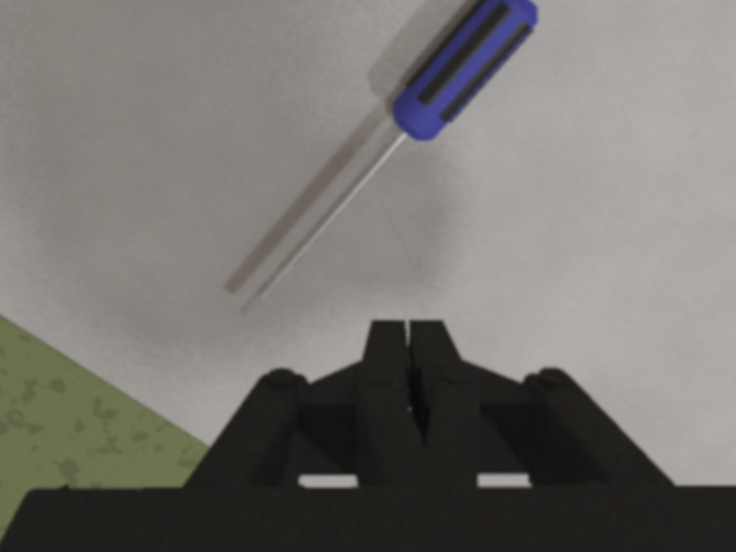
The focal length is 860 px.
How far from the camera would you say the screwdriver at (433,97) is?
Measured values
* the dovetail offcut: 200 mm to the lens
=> About 241 mm.
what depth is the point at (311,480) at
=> About 319 mm.
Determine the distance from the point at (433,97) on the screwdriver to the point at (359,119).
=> About 29 mm.
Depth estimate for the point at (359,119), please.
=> About 261 mm.
